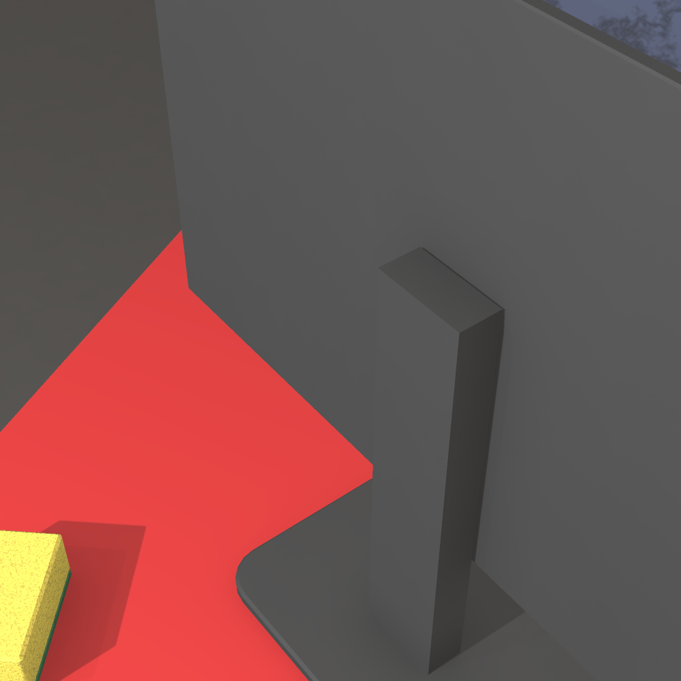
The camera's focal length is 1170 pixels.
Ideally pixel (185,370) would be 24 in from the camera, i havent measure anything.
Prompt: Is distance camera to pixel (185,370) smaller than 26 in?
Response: no

